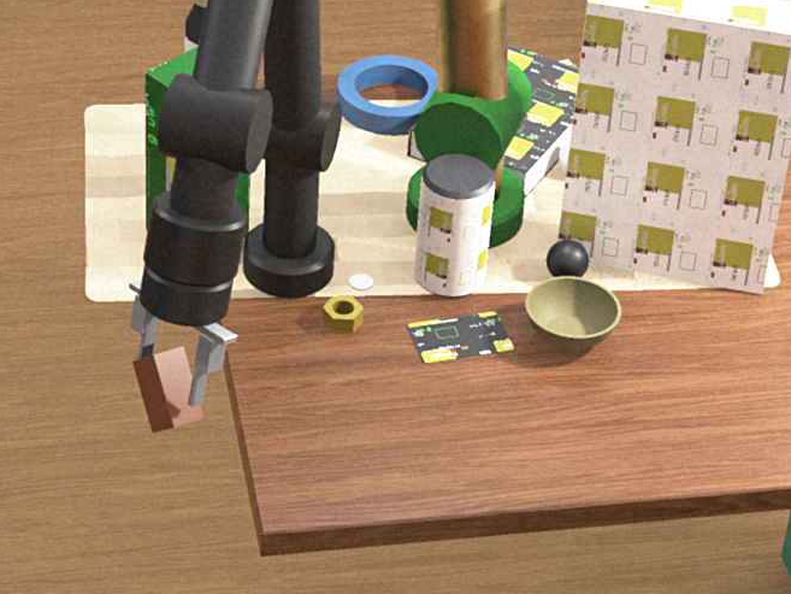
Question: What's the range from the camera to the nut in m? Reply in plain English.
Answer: 2.14 metres, roughly.

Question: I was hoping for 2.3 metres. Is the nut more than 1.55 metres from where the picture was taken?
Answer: yes

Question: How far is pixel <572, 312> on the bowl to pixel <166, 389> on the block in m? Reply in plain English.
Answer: I'd say 0.47 metres.

